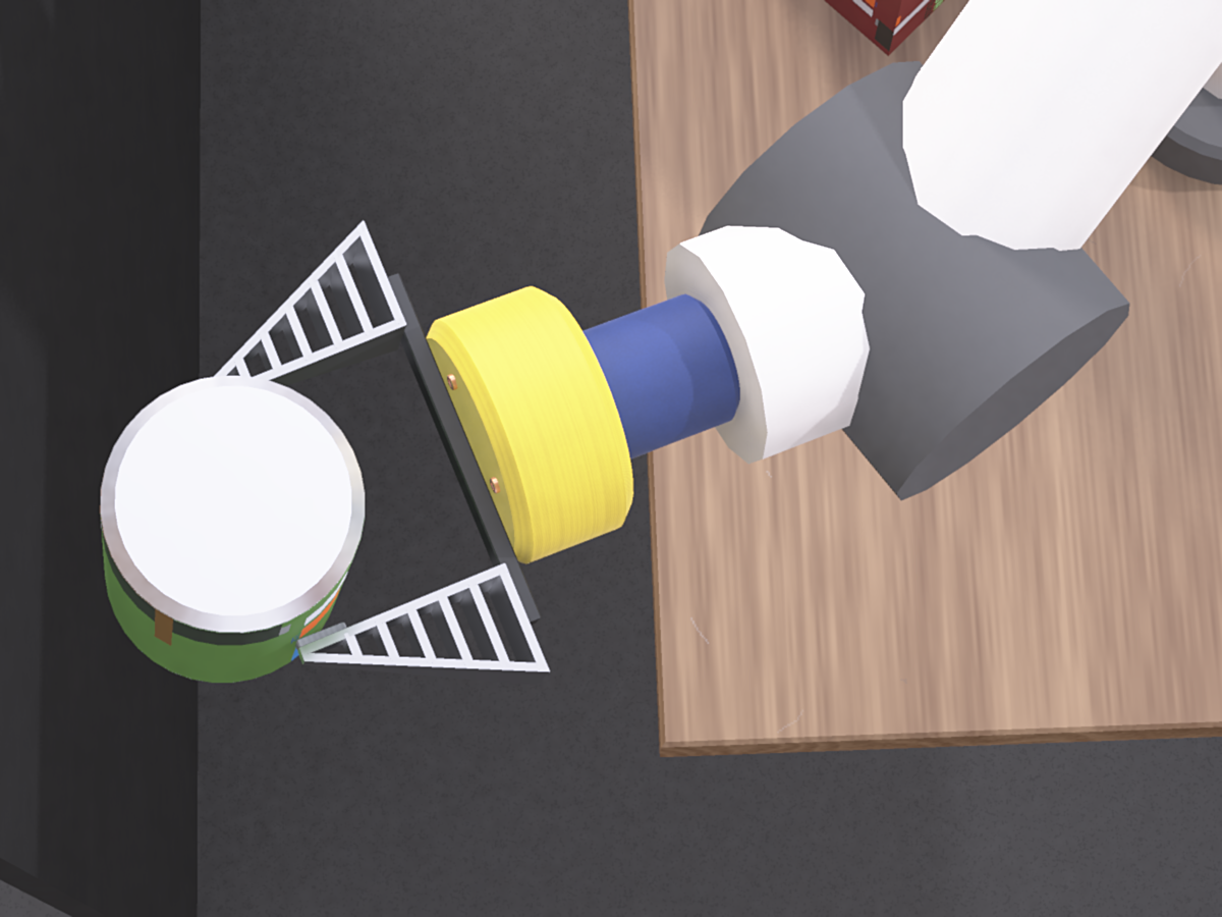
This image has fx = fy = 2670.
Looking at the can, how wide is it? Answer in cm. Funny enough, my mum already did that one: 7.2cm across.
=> 7.2cm.
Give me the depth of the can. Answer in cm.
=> 74.6cm.
